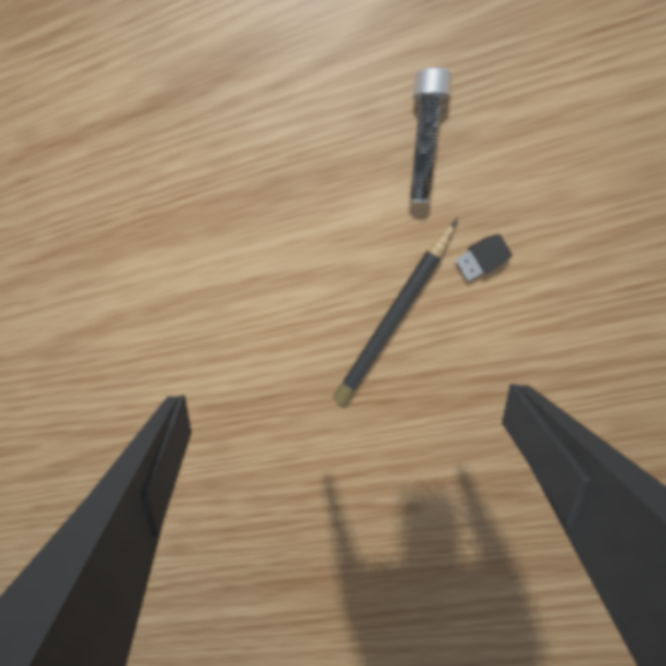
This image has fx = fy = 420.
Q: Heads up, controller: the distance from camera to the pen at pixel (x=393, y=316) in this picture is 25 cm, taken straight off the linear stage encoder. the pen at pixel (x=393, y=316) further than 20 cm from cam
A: yep
